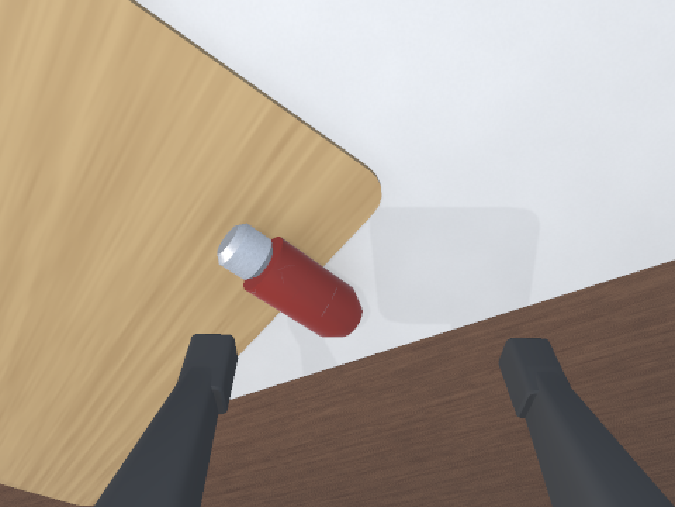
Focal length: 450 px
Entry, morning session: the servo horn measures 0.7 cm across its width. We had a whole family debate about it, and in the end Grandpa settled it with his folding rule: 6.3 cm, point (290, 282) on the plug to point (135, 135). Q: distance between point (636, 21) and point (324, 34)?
8.1 cm

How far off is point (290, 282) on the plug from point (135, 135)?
6.3 cm

